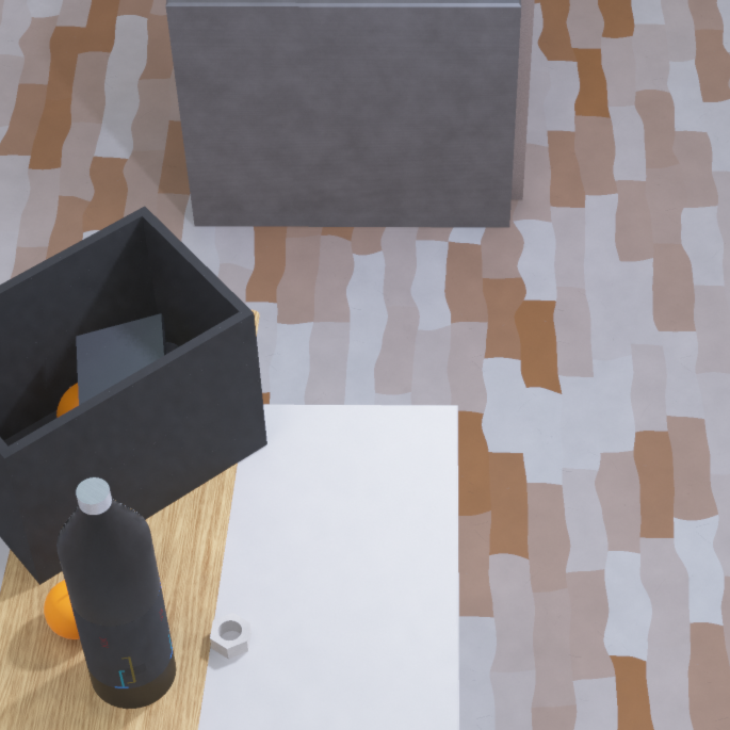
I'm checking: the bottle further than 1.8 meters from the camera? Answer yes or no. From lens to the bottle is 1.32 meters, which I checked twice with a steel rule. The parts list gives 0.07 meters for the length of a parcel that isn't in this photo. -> No
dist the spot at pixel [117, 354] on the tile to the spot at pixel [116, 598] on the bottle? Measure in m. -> I get 0.27 meters.
